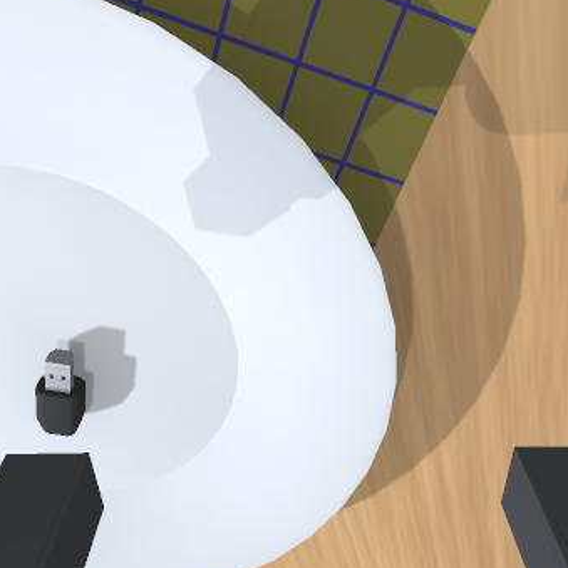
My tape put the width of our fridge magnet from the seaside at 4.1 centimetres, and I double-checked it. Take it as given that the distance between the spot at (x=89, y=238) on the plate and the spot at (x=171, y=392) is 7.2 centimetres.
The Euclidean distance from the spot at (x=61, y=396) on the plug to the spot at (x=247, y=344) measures 7.3 centimetres.
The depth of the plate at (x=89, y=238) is 20.7 centimetres.
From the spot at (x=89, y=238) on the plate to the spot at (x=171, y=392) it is 7.2 centimetres.
